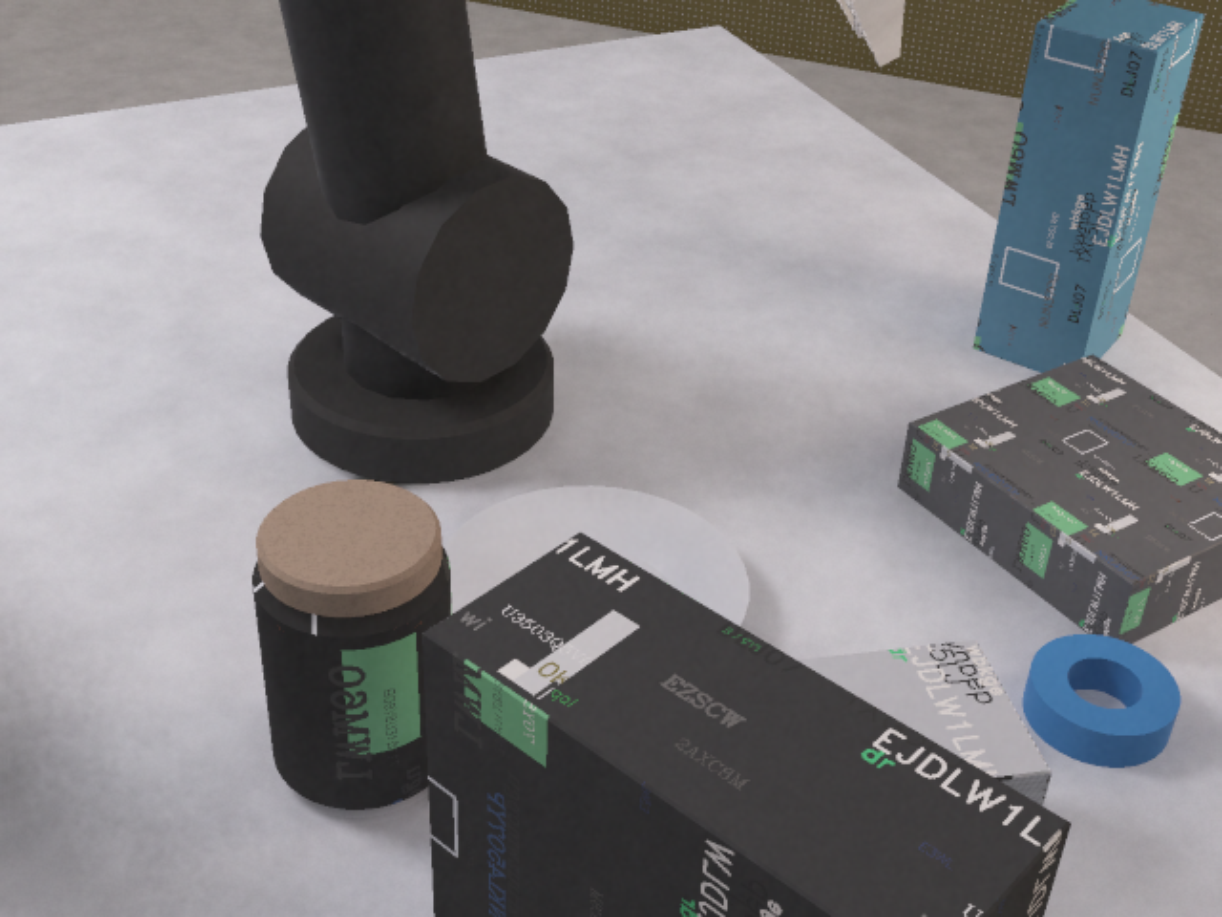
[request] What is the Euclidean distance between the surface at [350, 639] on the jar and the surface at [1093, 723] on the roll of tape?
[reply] 0.315 m
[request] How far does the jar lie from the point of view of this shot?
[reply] 0.582 m
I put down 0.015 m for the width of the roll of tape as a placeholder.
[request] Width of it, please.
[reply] 0.062 m
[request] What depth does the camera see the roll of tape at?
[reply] 0.671 m
